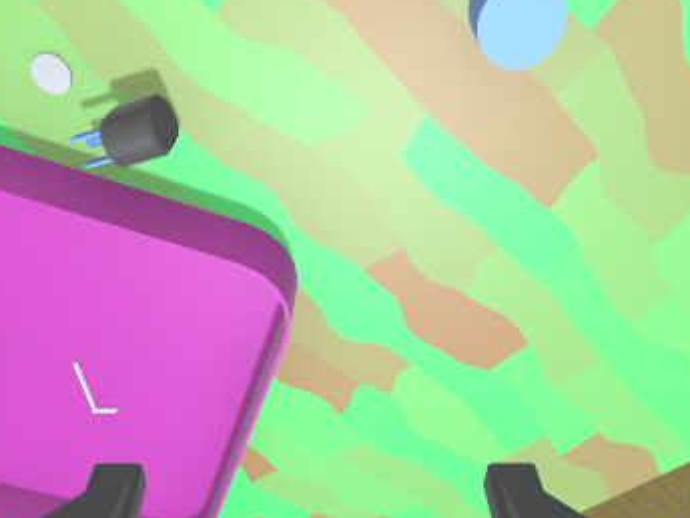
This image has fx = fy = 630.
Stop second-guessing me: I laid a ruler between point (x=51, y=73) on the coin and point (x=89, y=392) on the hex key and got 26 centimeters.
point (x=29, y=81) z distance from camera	37.5 centimeters
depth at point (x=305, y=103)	37.8 centimeters
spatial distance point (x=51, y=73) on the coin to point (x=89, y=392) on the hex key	26 centimeters
